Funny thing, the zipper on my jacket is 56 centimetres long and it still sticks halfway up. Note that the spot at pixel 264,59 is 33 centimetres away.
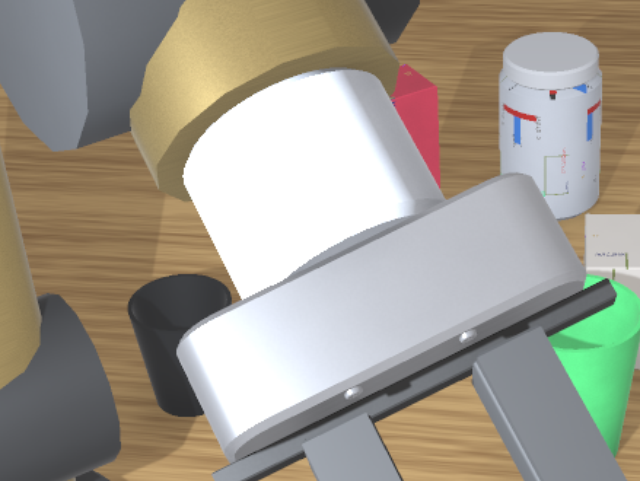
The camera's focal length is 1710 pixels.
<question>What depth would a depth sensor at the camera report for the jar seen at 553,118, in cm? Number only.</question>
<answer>89</answer>
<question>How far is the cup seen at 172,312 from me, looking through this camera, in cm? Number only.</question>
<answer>82</answer>
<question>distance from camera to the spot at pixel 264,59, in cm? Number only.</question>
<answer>33</answer>
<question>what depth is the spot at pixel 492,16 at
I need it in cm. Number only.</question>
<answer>115</answer>
